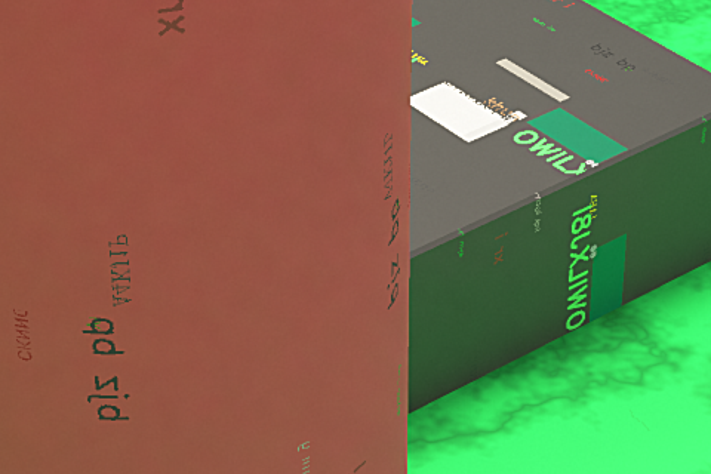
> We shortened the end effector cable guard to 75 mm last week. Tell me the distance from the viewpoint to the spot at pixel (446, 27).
483 mm
